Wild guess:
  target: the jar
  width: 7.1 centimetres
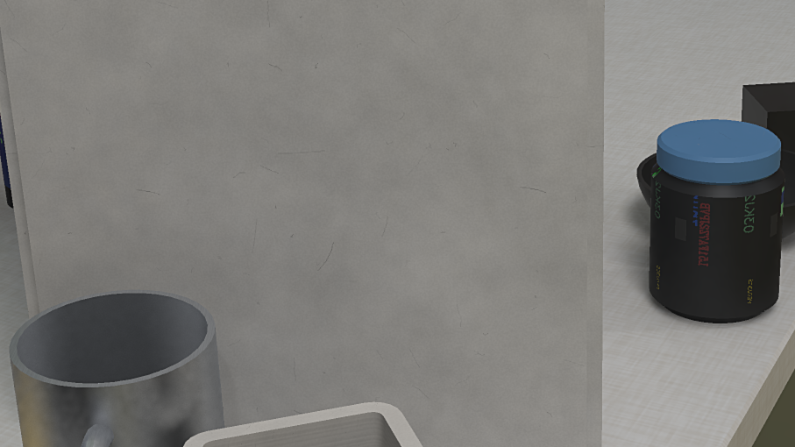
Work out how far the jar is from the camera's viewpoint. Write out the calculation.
True size: about 6.6 cm
Endpoints: (650, 218), (782, 224)
Size in pixels = sqrt((782 - 650)^2 + (224 - 218)^2) = 132 px
Focal length: about 1460 px
Distance = focal length * true size / size in pixels = 1460 * 6.6 / 132 = 73.0 cm
